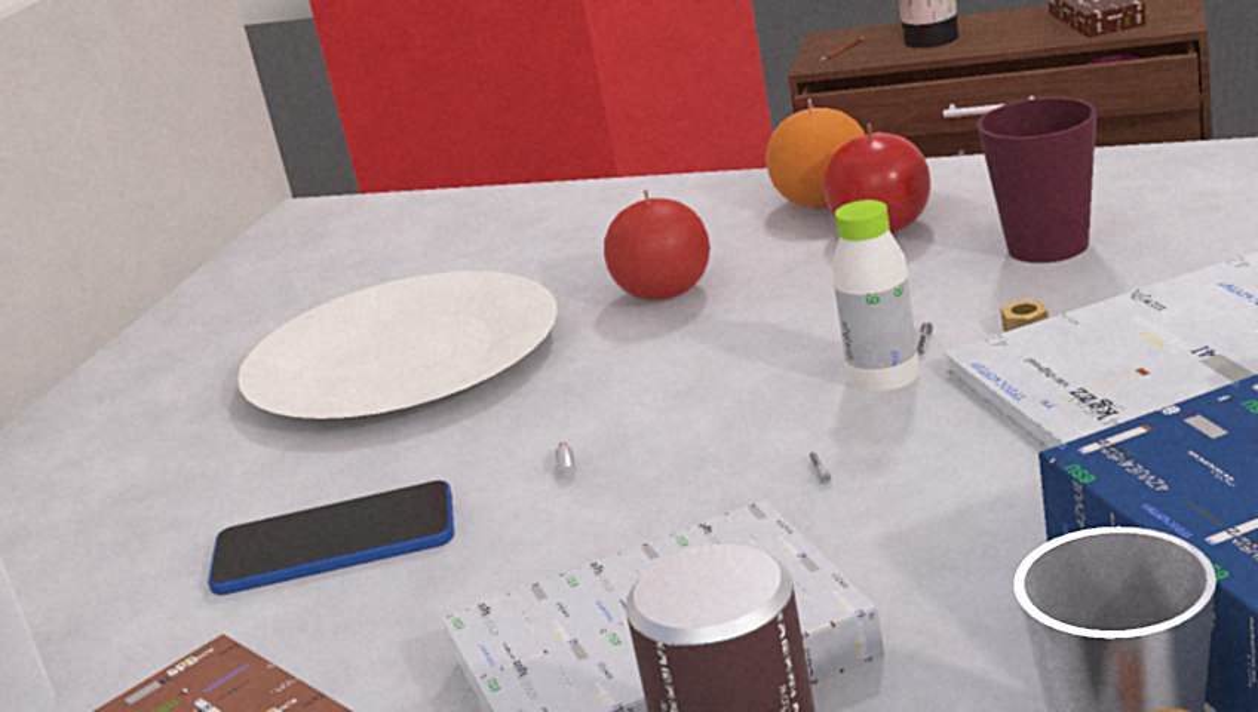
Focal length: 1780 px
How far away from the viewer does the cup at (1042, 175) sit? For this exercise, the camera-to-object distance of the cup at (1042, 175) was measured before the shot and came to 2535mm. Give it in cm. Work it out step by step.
Depth = 253.5 cm, as given
There's nothing to calculate: the depth is 253.5 cm.
